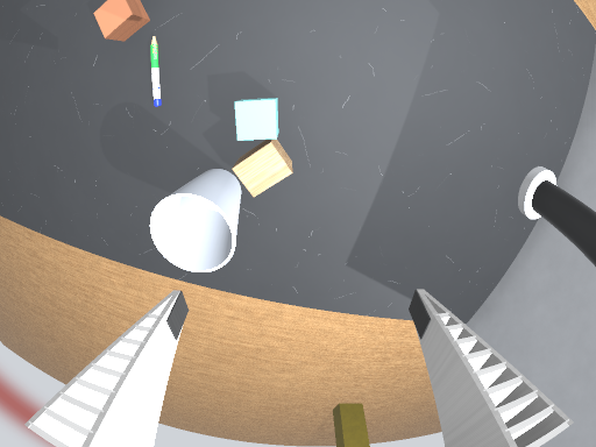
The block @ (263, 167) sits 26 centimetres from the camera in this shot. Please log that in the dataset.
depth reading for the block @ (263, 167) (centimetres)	26
